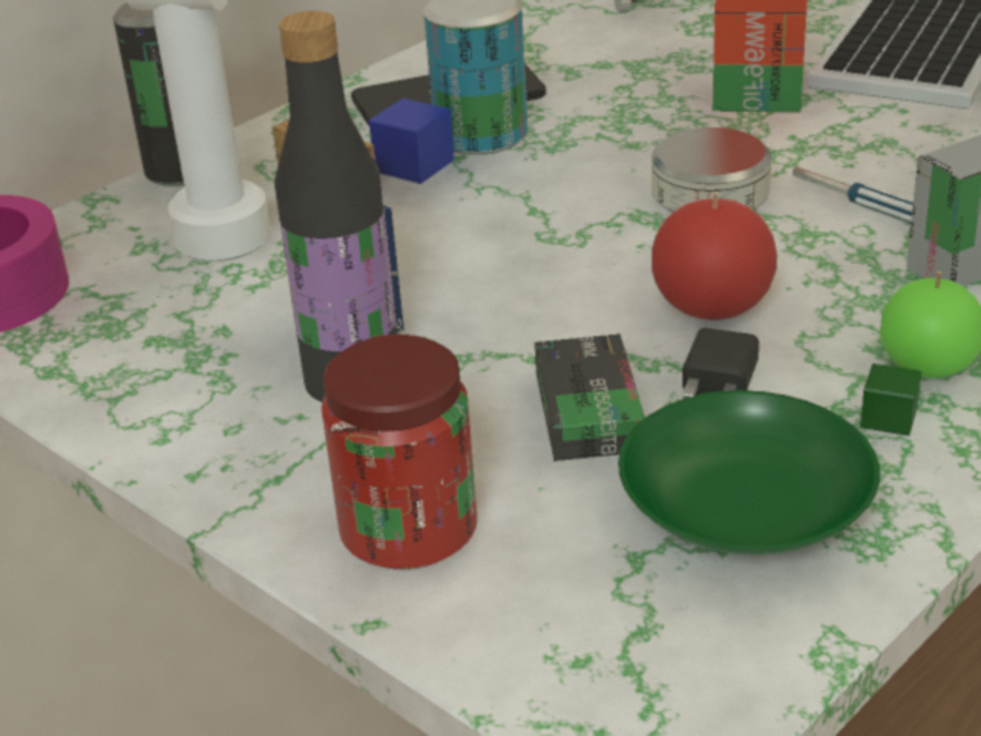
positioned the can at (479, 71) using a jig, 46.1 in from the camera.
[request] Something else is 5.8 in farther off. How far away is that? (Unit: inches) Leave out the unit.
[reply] 51.9
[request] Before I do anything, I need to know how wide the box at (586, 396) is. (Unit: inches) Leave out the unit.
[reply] 2.1
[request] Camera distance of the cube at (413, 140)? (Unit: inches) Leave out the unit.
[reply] 45.6
